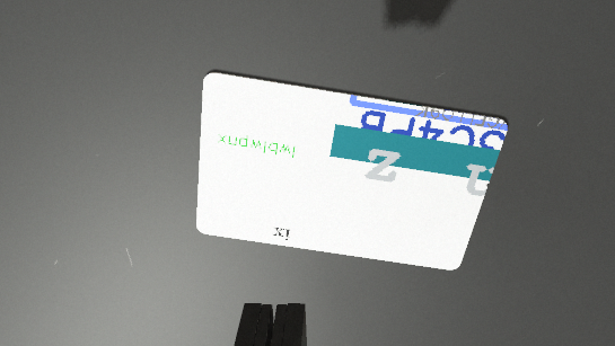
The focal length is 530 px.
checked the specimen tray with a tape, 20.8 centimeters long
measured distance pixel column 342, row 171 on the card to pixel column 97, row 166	7.4 centimeters
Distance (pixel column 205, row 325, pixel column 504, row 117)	12.4 centimeters
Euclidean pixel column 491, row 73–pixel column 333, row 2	4.6 centimeters
